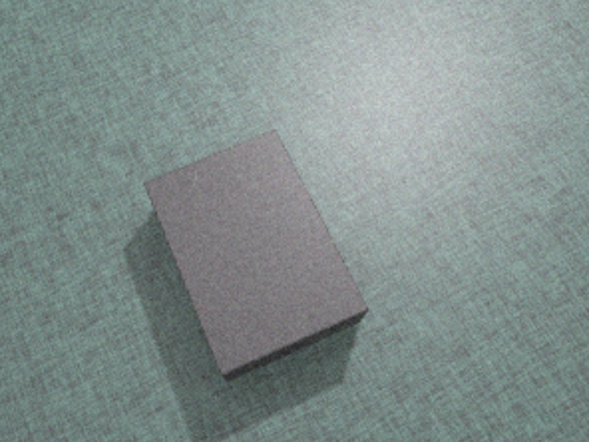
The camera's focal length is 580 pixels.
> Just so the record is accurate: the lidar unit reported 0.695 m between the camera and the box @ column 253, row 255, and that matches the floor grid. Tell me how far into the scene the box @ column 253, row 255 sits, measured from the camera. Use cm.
Based on your figure, 69.5 cm.
